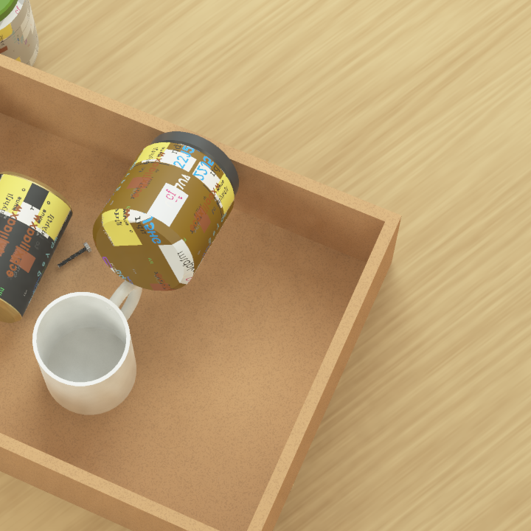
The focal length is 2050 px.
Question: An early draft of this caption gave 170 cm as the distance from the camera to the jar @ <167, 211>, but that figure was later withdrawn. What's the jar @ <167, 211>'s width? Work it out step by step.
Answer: Distance from the camera ≈ 162.0 cm
Edges: (120, 181), (213, 239)
Apparent span = √((213 − 120)² + (239 − 181)²) = 110 px
Physical span = distance from the camera × apparent span / focal length = 162.0 × 110 / 2050 = 8.7 cm
